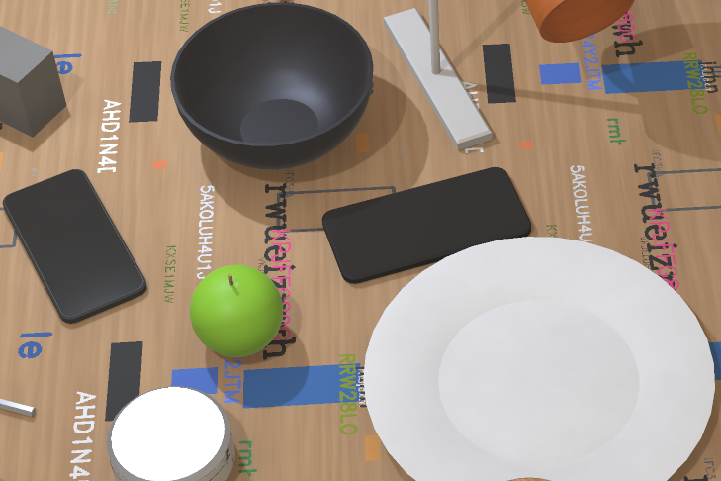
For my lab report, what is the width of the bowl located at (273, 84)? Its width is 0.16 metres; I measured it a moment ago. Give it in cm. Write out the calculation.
Physical span ≈ 16.0 cm (as stated)
There's nothing to calculate: the width is 16.0 cm.
